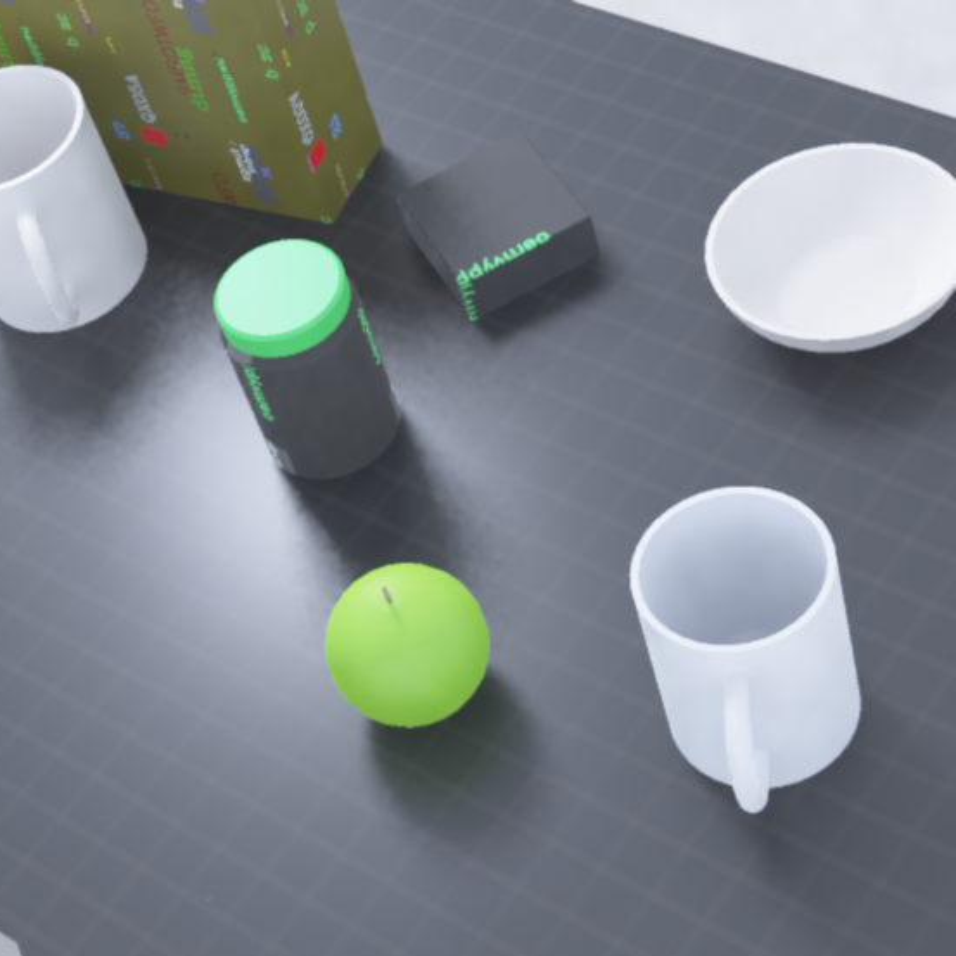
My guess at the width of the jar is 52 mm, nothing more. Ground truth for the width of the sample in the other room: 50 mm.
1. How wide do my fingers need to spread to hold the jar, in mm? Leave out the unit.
65
